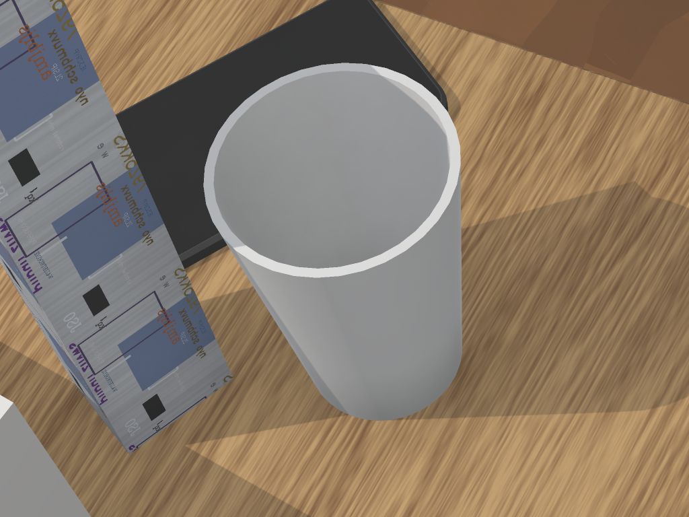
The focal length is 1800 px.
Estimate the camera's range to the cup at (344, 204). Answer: ~58.4 centimeters
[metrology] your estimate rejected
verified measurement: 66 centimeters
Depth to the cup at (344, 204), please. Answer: 66 centimeters
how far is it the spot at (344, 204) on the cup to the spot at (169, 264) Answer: ~7.6 centimeters
